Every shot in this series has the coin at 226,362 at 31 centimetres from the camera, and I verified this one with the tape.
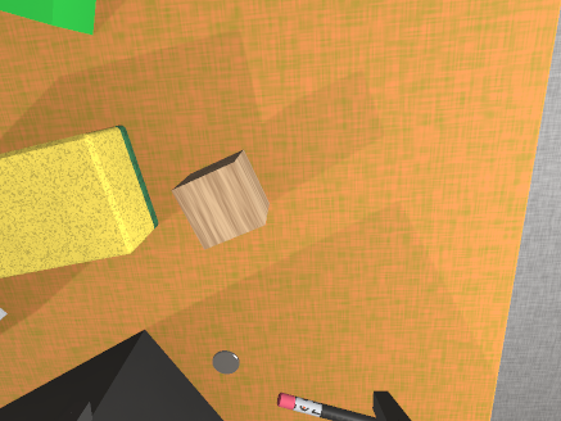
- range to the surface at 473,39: 22 centimetres
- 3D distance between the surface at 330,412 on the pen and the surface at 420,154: 23 centimetres
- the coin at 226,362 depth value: 31 centimetres
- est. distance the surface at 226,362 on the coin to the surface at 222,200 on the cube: 17 centimetres
